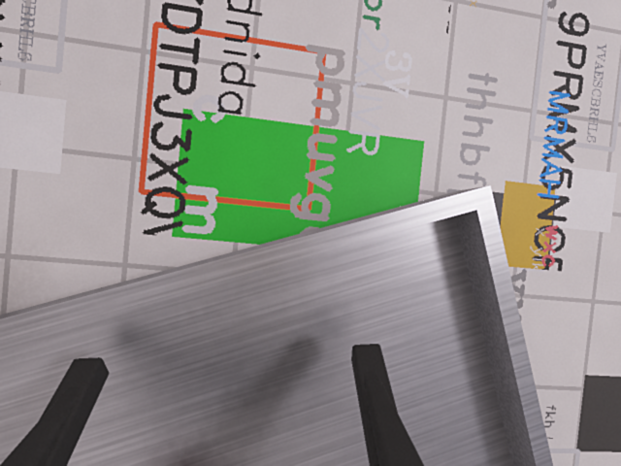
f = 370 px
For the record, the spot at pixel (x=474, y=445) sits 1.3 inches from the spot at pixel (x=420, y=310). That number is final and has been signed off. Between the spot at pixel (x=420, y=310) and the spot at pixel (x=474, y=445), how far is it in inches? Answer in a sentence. From the spot at pixel (x=474, y=445) to the spot at pixel (x=420, y=310) it is 1.3 inches.
